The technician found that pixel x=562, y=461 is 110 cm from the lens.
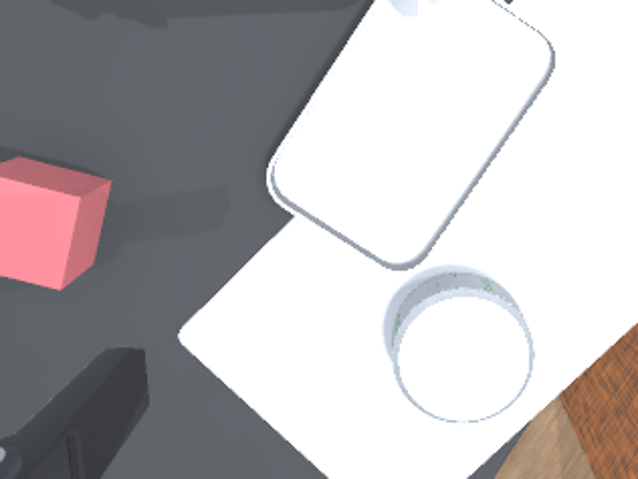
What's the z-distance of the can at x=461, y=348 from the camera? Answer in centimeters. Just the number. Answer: 36.6
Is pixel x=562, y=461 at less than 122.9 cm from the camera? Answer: Yes
